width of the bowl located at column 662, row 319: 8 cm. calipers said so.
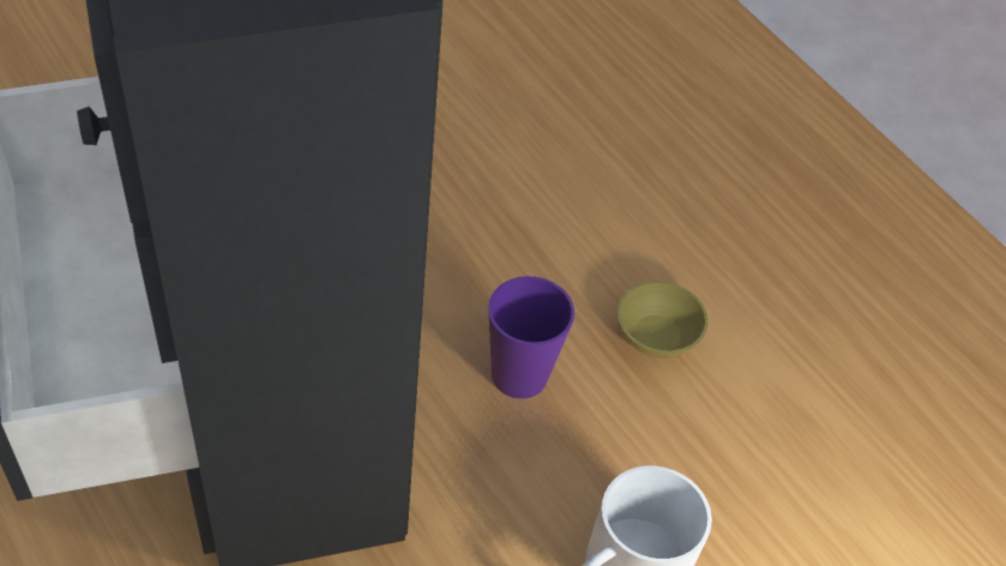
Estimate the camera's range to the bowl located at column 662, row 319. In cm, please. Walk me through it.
Actual size ≈ 8.0 cm (from the question)
Opposite edges: (631, 288), (691, 348)
Apparent size = √((691 - 631)² + (348 - 288)²) = 85 px
Focal length ≈ 1310 px
Distance = focal length × actual size / apparent size = 1310 × 8.0 / 85 = 123.3 cm
